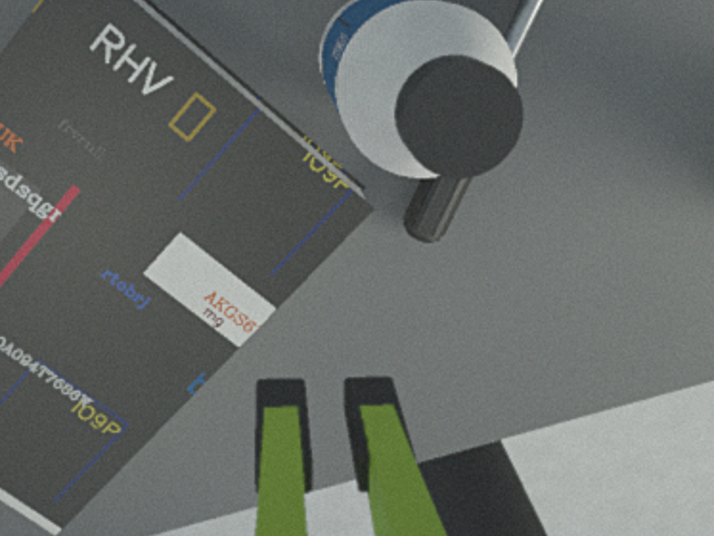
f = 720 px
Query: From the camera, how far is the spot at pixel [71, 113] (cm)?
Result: 26.8 centimetres.
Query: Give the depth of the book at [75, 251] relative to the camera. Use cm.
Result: 29.1 centimetres.
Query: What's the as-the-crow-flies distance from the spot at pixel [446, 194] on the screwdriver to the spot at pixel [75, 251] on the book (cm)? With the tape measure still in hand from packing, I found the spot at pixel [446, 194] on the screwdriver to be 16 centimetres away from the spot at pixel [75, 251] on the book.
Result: 16 centimetres.
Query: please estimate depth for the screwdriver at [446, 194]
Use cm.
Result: 31.3 centimetres.
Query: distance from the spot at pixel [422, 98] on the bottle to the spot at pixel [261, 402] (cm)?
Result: 8.6 centimetres.
